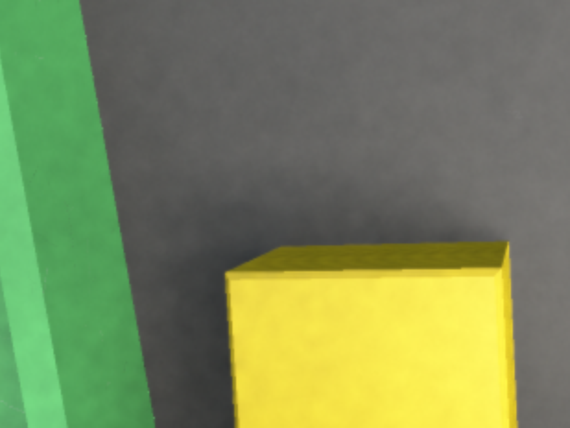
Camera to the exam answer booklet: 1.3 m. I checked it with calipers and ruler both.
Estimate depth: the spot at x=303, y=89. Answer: 0.123 m
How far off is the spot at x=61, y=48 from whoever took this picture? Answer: 0.125 m
